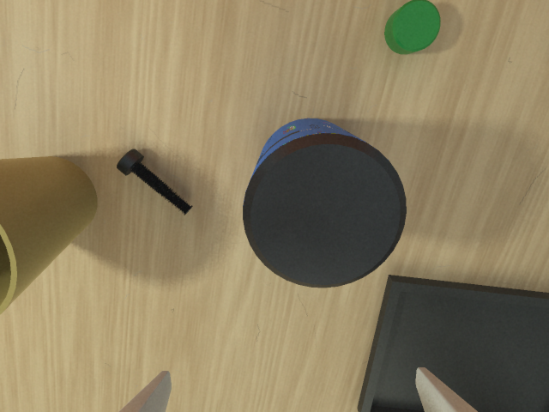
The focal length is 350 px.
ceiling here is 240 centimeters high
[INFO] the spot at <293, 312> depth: 30 centimeters
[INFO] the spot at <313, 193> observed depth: 15 centimeters
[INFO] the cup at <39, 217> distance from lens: 19 centimeters
